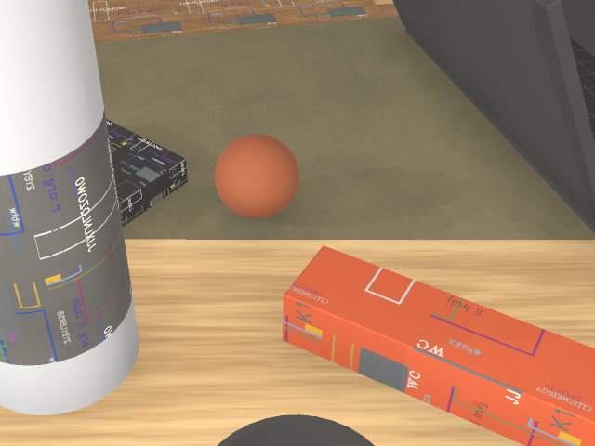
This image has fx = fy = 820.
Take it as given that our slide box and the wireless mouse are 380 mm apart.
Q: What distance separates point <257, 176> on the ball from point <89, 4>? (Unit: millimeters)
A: 2195
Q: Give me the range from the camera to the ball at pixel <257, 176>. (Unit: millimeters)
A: 511
